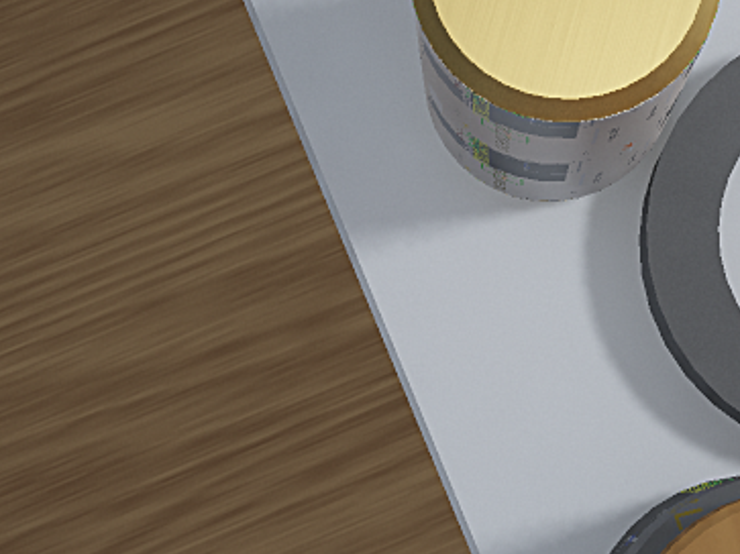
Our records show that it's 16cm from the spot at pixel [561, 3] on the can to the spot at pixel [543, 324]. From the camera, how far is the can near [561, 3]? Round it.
around 49cm

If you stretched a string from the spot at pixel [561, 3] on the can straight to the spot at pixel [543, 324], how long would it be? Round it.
16cm

